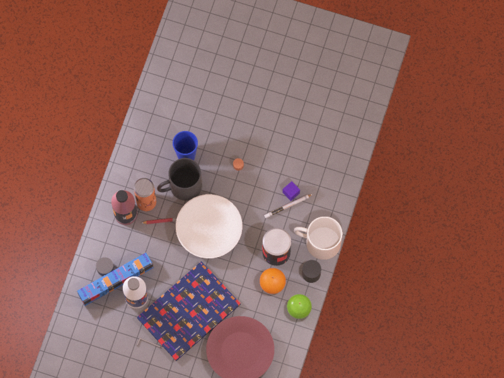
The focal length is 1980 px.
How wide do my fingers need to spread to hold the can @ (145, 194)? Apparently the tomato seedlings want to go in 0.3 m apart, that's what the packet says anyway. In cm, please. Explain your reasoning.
Depth ≈ 513.2 cm
Edges: (135, 196), (154, 192)
Span in the image = sqrt((154 - 135)^2 + (196 - 192)^2) = 19 px
True span = depth * span in the image / focal length = 513.2 * 19 / 1980 = 4.9 cm
